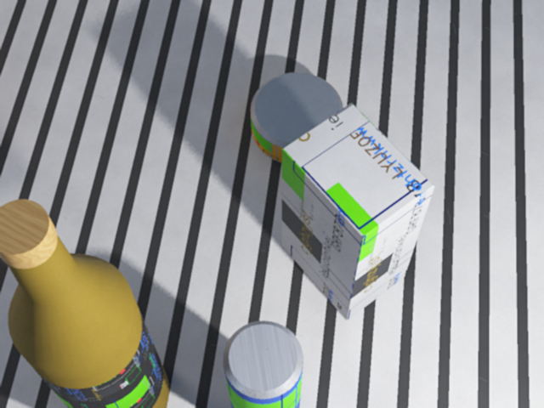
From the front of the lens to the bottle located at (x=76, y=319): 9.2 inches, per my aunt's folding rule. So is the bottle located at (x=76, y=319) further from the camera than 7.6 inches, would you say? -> Yes.
